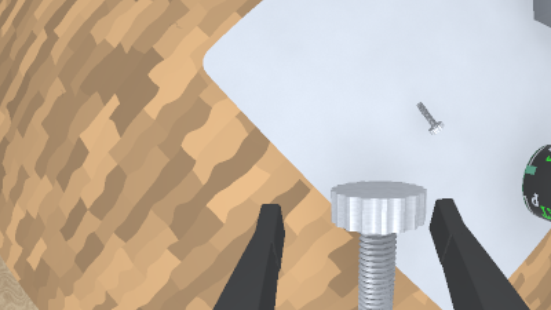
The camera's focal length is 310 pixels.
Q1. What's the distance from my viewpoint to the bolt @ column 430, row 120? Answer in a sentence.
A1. The distance from the camera to the bolt @ column 430, row 120 is 158 mm.

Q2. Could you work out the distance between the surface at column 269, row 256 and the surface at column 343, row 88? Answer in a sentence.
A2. The Euclidean distance from the surface at column 269, row 256 to the surface at column 343, row 88 measures 104 mm.

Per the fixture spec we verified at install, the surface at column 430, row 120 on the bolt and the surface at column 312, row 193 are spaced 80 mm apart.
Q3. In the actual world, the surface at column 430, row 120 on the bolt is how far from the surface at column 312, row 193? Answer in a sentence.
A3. The Euclidean distance from the surface at column 430, row 120 on the bolt to the surface at column 312, row 193 measures 80 mm.

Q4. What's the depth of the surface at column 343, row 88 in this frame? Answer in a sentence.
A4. The distance from the camera to the surface at column 343, row 88 is 168 mm.

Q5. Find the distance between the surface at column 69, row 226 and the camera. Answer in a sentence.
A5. The camera is separated from the surface at column 69, row 226 by 196 mm.

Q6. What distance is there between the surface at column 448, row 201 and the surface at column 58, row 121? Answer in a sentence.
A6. From the surface at column 448, row 201 to the surface at column 58, row 121 it is 247 mm.

